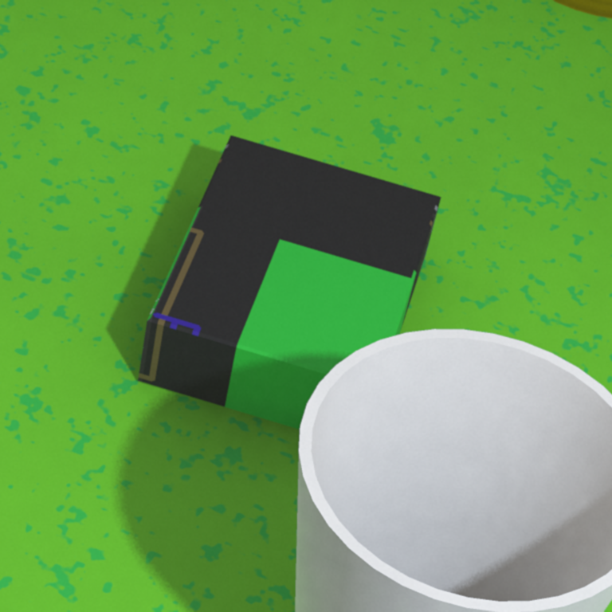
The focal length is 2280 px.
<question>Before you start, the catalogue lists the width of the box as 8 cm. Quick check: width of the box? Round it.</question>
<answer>The answer is 8 cm.</answer>
